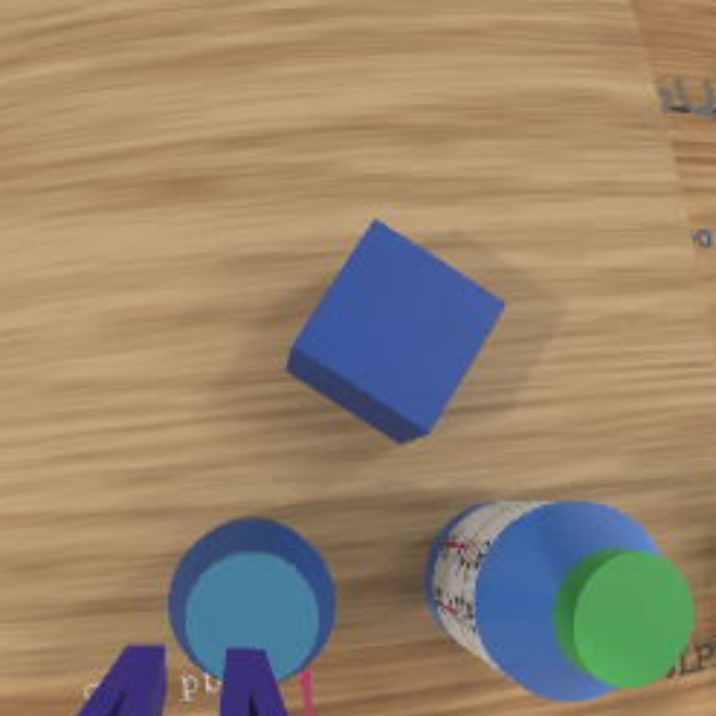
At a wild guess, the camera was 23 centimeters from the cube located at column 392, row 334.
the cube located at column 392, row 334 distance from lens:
23.3 centimeters
